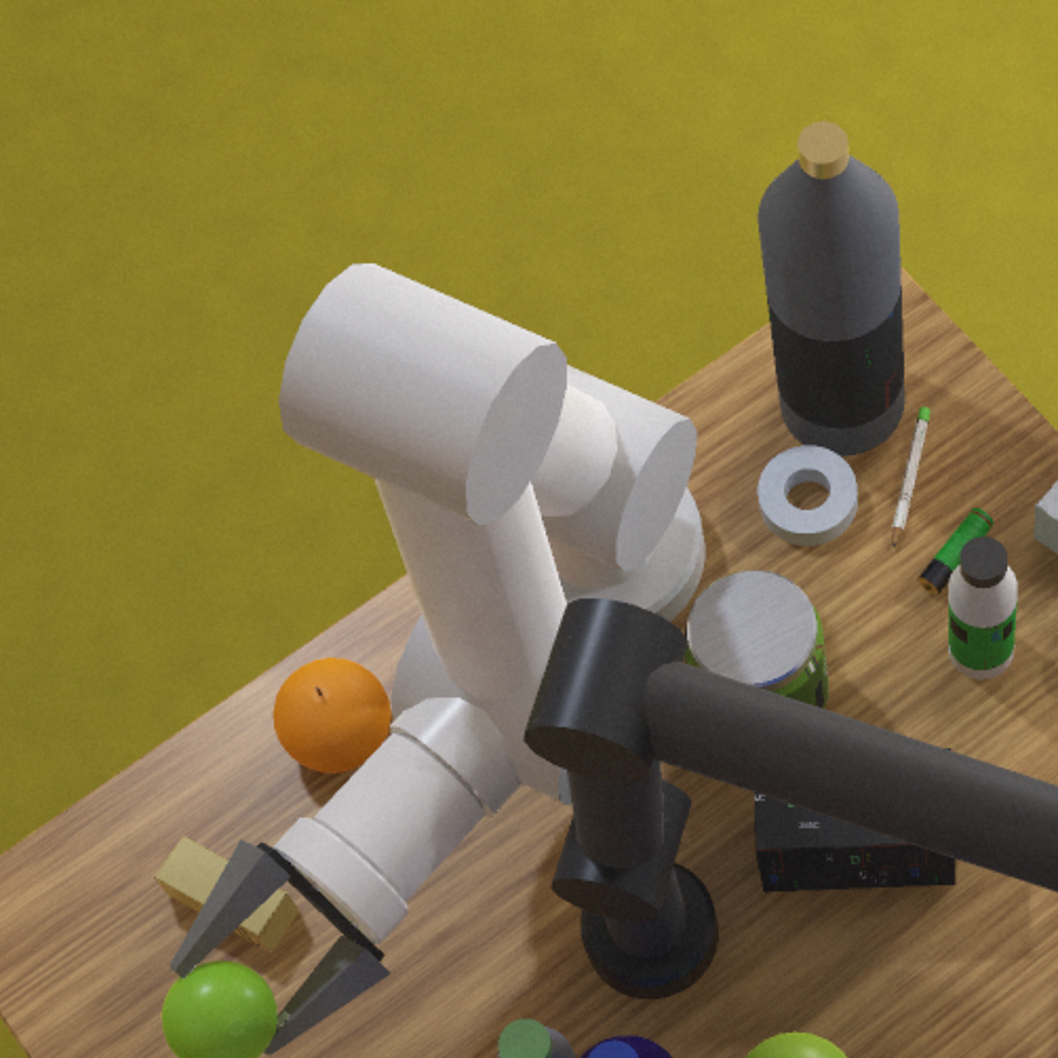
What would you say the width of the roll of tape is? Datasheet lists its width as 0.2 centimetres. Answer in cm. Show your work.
0.2 centimetres can't be right, so I'll go by the picture.
Depth ≈ 180.4 cm
Edge pixels: (759, 495), (856, 495)
Apparent size = 856 - 759 = 97 px
Focal length ≈ 2640 px
Physical size = depth · apparent size / focal length = 180.4 · 97 / 2640 = 6.6 cm
